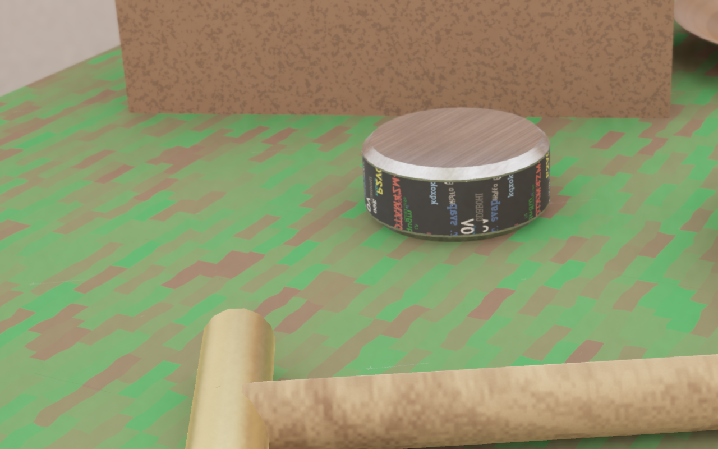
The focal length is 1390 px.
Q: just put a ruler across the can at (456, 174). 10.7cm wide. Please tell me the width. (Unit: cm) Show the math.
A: Real span ≈ 10.7 cm (given)
So the width is 10.7 cm.
